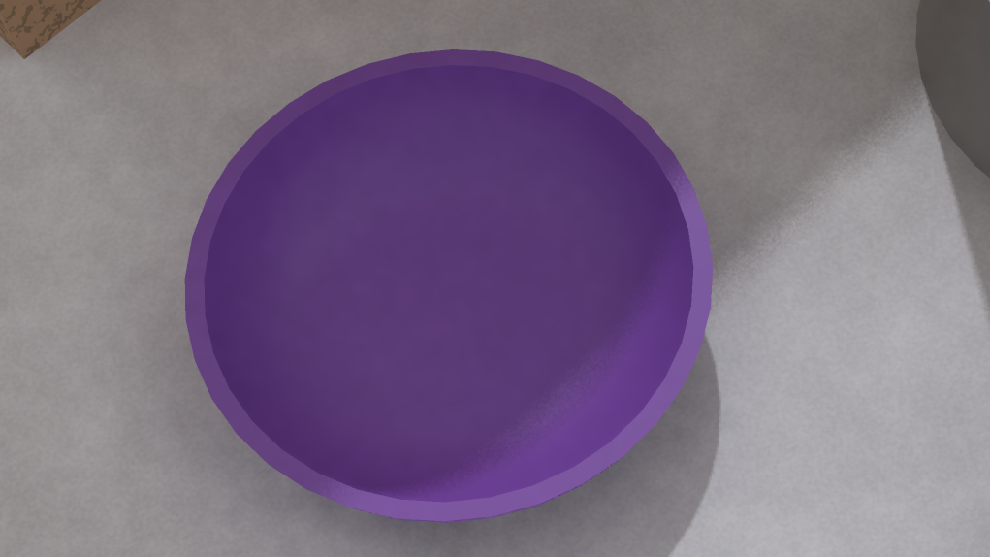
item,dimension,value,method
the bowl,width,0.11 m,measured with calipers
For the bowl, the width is 0.11 m.
